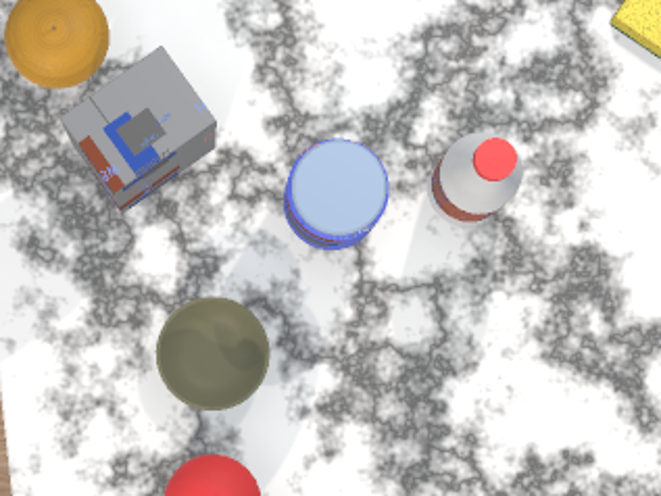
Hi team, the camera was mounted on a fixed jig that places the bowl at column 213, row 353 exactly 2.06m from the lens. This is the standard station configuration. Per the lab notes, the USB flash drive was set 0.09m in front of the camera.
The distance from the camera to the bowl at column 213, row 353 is 2.06m.
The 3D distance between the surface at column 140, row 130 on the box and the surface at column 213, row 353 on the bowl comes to 0.24m.
